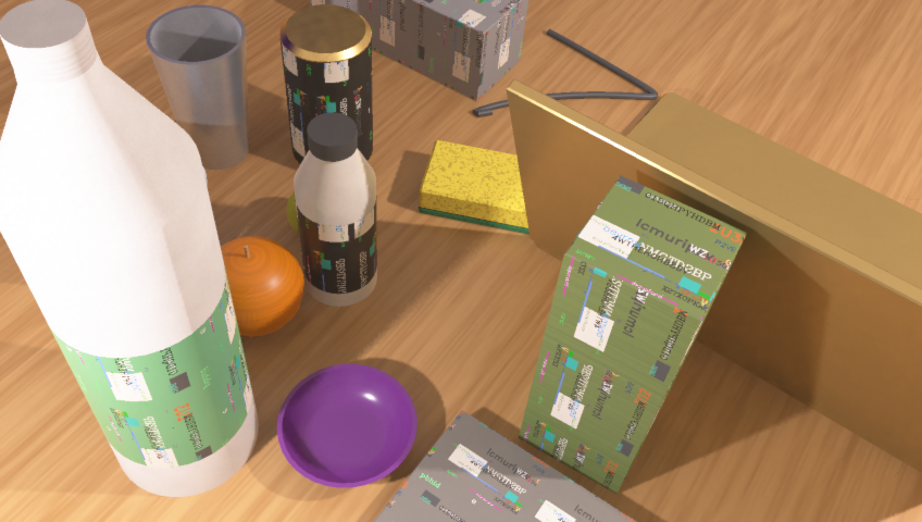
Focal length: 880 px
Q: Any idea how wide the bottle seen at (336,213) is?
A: 50 millimeters.
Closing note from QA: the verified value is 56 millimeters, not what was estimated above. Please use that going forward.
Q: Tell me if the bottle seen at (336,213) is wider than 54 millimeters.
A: Yes.
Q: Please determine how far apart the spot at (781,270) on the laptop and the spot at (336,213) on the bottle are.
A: 297 millimeters.
